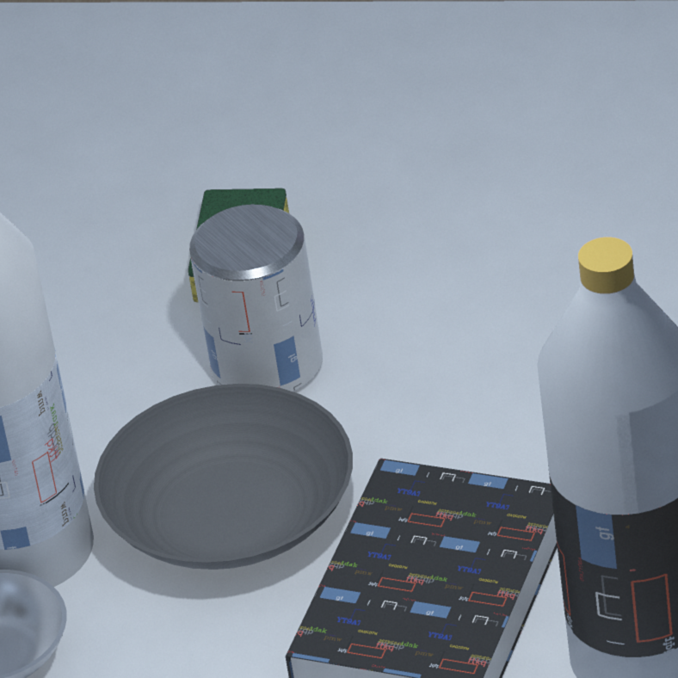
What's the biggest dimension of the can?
0.12 m.
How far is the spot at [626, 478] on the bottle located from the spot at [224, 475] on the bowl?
0.39 m.
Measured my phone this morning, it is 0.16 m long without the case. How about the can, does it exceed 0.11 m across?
No.
